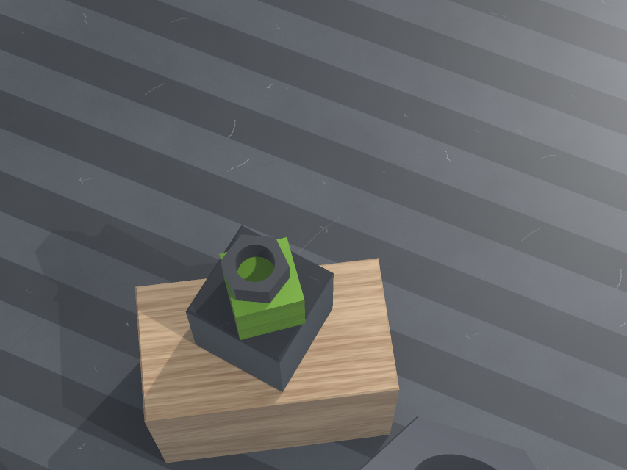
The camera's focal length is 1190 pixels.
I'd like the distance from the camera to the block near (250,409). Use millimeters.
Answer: 440
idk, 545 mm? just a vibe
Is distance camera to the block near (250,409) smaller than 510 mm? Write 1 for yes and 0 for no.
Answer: 1
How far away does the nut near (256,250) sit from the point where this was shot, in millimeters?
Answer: 391
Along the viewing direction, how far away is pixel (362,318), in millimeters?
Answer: 452
